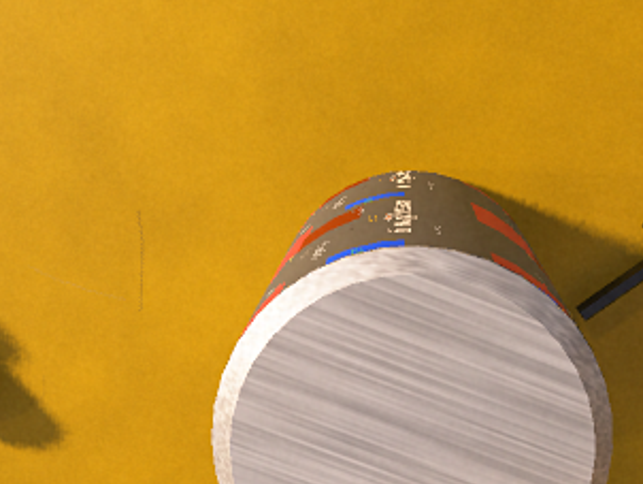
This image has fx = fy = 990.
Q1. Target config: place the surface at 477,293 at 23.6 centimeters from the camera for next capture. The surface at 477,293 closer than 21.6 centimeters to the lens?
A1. Yes

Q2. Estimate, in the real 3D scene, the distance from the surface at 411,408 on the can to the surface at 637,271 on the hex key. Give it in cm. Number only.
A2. 12.4

